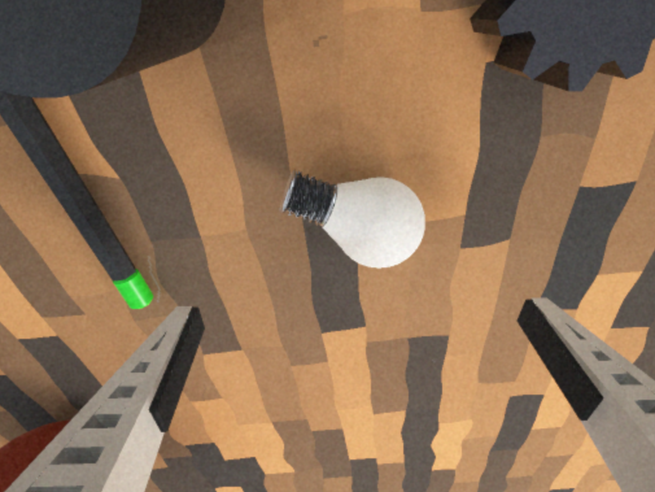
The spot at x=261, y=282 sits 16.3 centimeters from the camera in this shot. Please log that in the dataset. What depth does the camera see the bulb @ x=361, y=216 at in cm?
11.2 centimeters

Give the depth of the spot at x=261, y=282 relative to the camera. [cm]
16.3 centimeters

